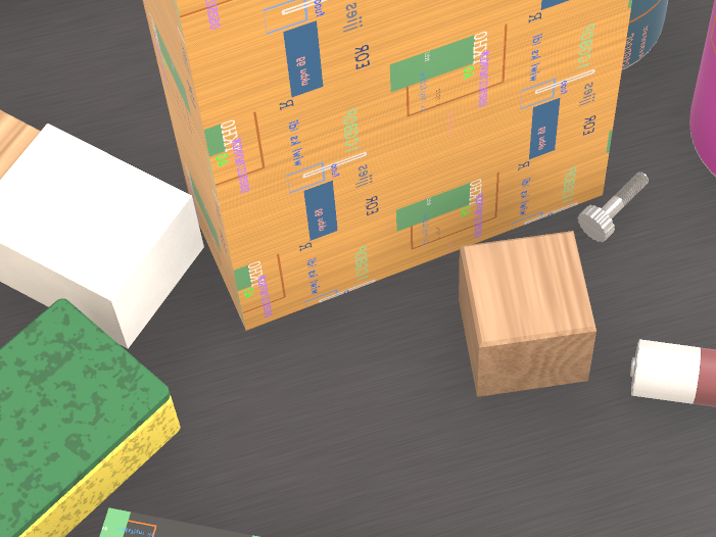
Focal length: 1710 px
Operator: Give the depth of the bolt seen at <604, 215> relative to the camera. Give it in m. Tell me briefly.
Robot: Close to 0.655 meters.
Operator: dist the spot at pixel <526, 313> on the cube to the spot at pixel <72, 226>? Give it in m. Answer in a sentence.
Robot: I get 0.169 meters.
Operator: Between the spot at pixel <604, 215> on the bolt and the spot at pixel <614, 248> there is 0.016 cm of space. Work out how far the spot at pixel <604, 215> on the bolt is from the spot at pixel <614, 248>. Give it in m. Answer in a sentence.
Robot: 0.016 cm can't be right. It looks like about 0.016 meters.
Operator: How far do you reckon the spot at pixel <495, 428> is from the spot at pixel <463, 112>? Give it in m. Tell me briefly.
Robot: Roughly 0.12 meters.
